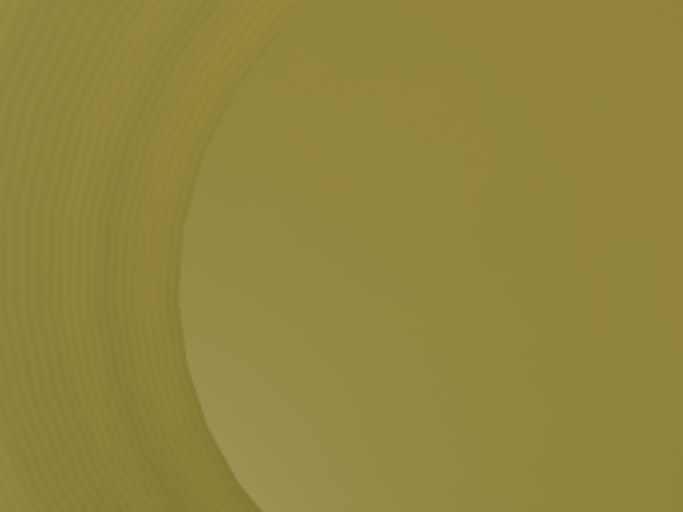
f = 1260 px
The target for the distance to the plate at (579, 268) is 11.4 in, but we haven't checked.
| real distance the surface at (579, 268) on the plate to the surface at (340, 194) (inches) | 1.4 |
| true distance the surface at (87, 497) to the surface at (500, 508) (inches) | 2.5 |
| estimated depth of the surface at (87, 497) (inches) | 7.7 |
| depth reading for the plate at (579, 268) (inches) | 7.1 |
